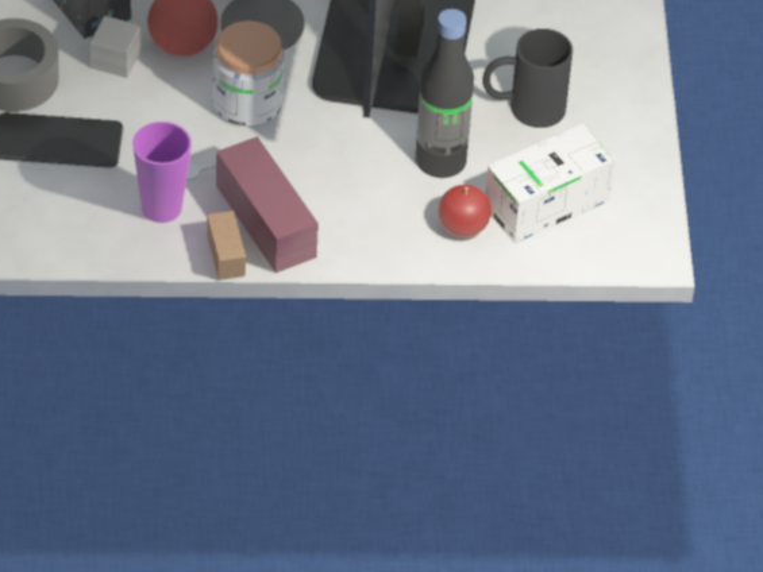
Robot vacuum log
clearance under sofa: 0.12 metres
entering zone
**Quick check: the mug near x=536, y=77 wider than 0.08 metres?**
Yep.

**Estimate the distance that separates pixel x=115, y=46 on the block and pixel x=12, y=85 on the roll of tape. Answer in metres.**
0.13 metres.

